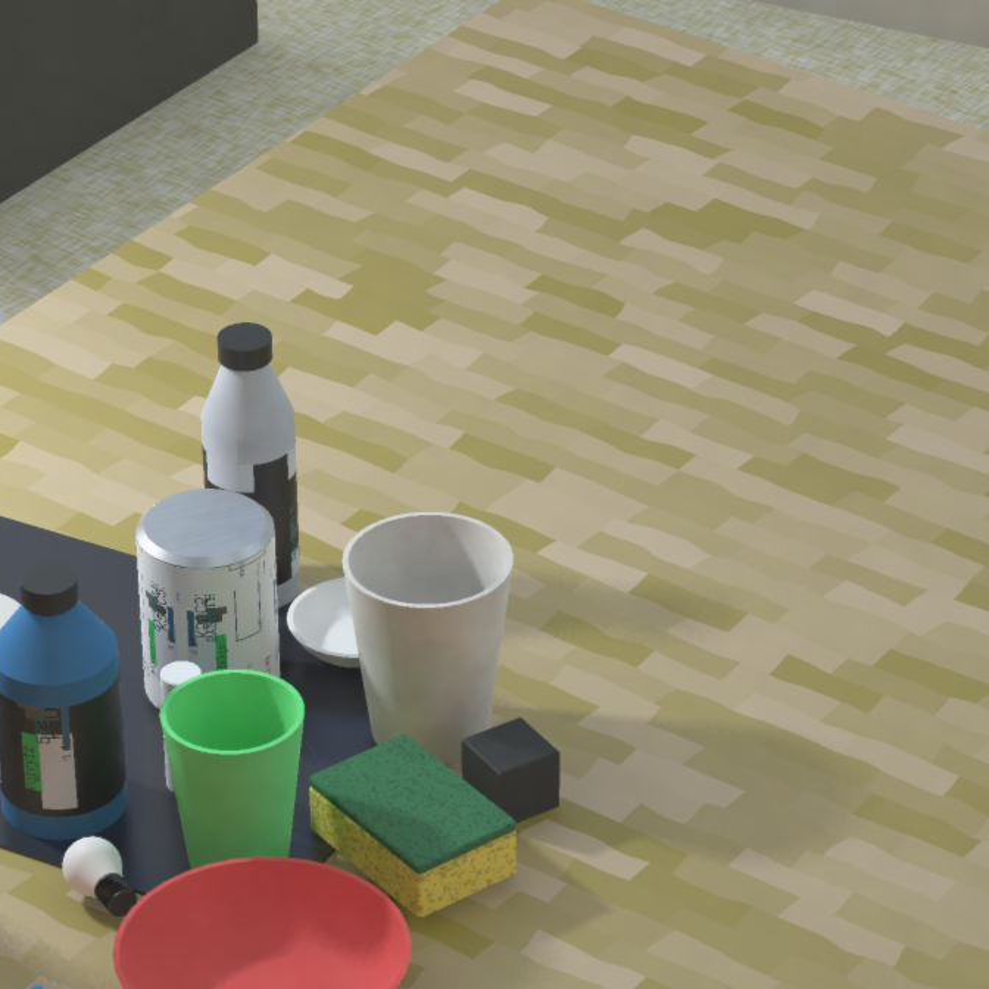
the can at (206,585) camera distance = 8 feet.
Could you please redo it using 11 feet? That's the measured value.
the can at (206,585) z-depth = 11 feet.
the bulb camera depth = 11 feet.
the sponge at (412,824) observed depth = 11 feet.
